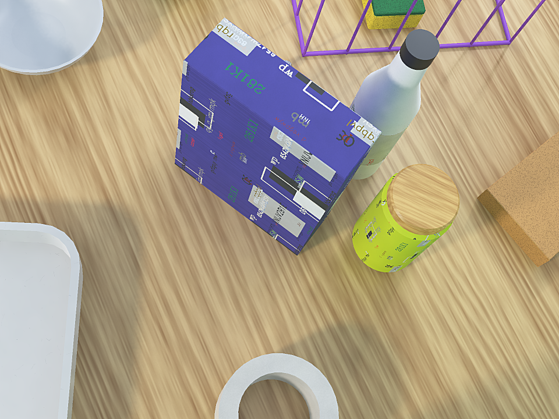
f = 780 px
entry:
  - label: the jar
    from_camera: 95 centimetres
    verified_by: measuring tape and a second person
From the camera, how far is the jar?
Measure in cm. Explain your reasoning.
Distance = 95.0 cm (as stated)
Answer: 95.0 cm
